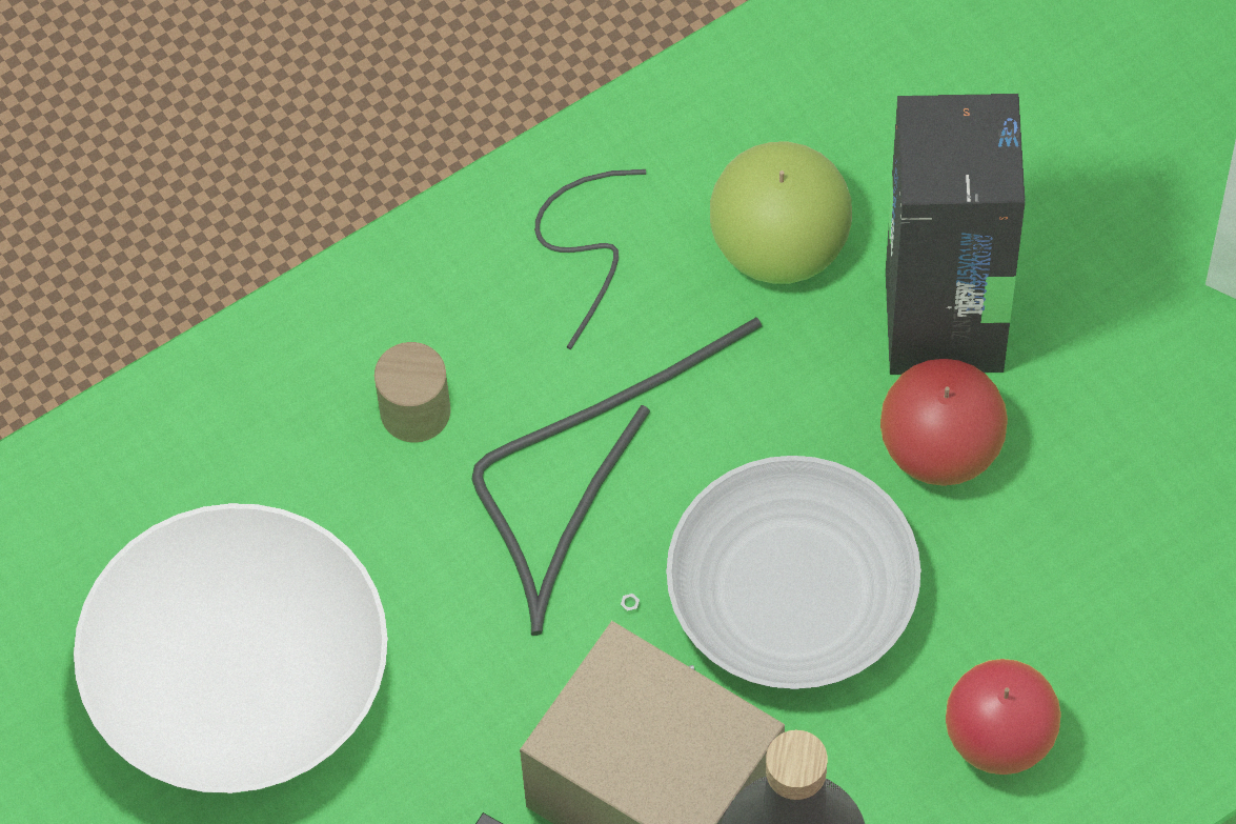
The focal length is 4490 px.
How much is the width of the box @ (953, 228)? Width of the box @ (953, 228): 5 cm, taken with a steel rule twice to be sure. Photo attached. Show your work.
True span ≈ 5.0 cm (your figure)
No estimate is needed, so the answer is 5.0 cm.
